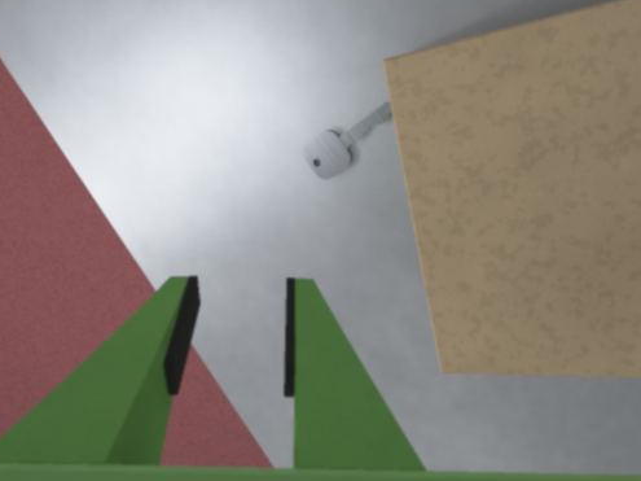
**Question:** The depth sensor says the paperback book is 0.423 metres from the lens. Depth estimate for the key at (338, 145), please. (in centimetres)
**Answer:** 23.4 cm

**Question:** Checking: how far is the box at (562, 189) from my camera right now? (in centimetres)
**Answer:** 16.2 cm

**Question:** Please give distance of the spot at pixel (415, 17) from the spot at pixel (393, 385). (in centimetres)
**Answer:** 19.5 cm

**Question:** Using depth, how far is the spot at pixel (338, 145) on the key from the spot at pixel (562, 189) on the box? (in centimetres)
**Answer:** 10.5 cm

